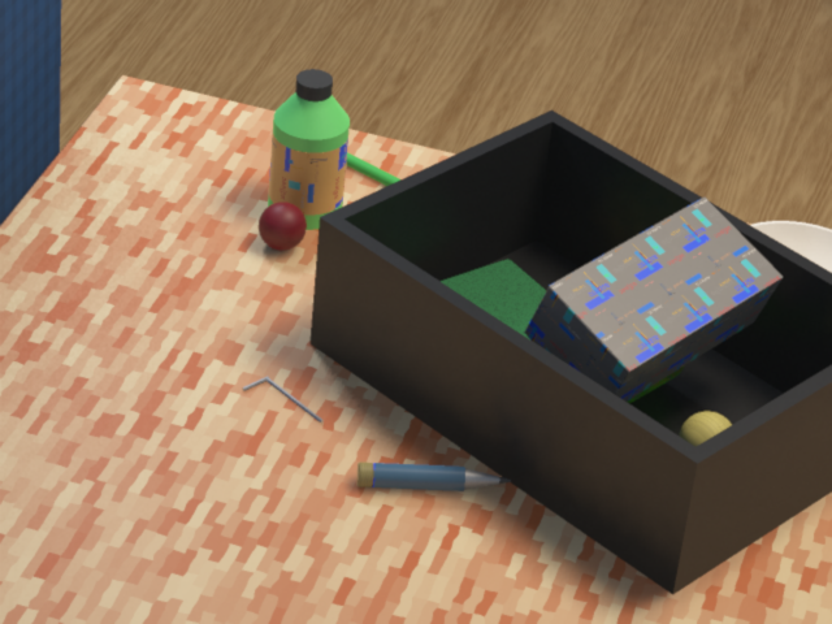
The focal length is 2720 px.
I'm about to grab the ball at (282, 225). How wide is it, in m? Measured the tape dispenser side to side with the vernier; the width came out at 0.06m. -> 0.04
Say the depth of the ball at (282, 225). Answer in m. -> 2.22
